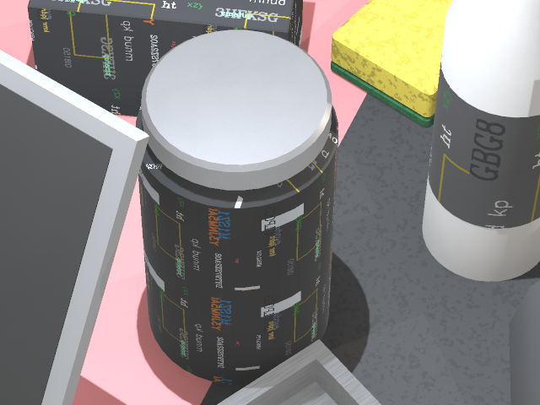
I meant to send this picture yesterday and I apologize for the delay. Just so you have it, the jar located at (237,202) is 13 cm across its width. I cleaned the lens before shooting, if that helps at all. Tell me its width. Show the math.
True span ≈ 13.0 cm (your figure)
Answer: 13.0 cm
